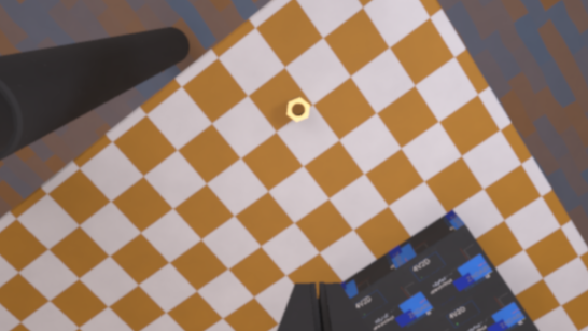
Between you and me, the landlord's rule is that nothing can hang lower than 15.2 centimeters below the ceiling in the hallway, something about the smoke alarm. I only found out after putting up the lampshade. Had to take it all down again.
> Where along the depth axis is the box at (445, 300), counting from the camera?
47.4 centimeters
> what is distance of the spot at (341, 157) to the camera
46.3 centimeters
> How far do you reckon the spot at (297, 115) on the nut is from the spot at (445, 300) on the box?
23.2 centimeters
